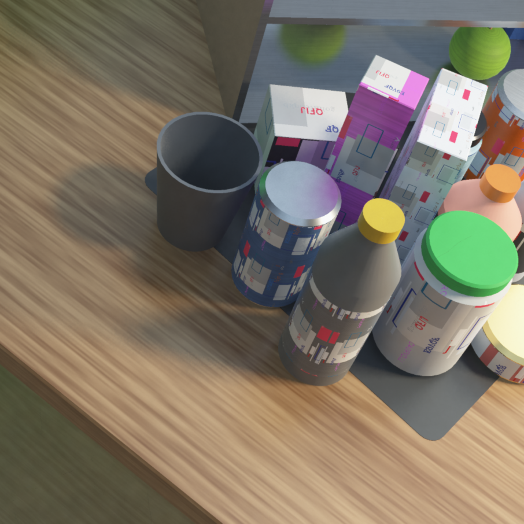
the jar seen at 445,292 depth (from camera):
755 millimetres.
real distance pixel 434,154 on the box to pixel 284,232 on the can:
127 millimetres.
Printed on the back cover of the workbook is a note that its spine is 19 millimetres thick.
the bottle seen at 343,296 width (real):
61 millimetres.
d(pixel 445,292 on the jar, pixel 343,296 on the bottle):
87 millimetres.
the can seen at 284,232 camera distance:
774 millimetres.
